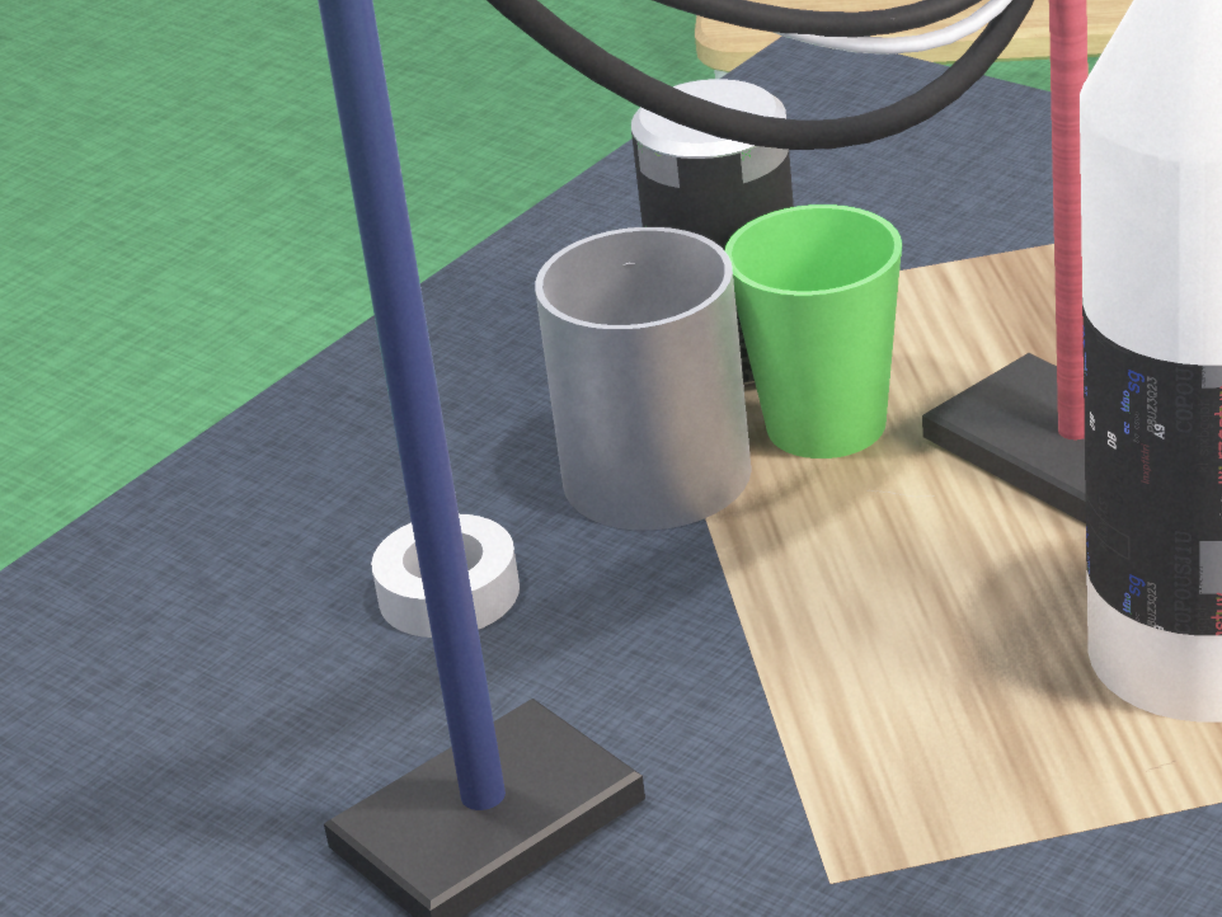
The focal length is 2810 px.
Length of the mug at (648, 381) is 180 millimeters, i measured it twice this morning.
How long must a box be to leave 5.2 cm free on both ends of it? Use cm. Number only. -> 28.4
